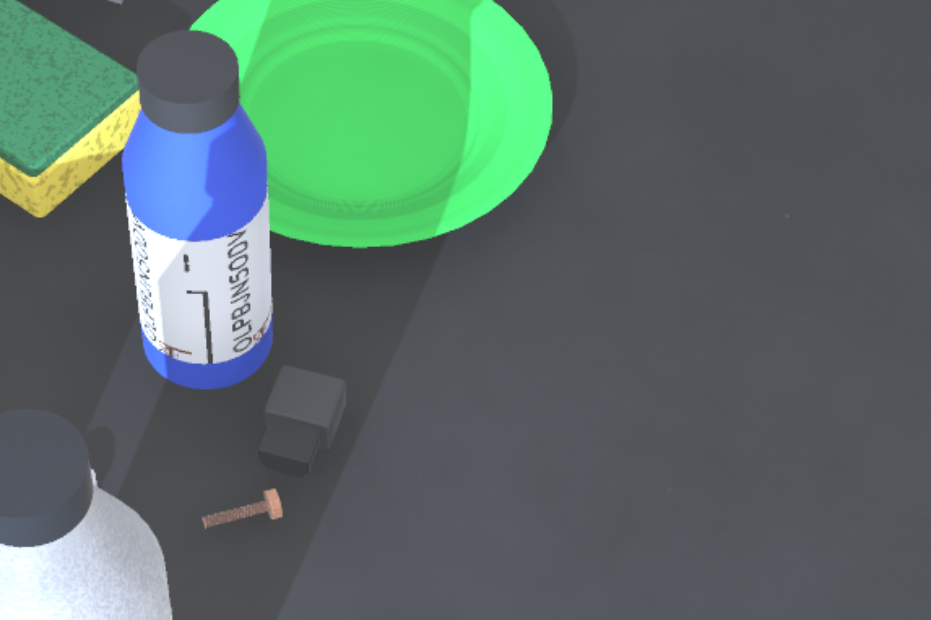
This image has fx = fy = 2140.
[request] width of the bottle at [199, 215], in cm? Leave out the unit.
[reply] 4.3
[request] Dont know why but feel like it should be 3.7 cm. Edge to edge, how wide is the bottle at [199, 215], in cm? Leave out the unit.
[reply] 4.3
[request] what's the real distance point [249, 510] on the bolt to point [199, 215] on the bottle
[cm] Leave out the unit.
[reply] 10.2
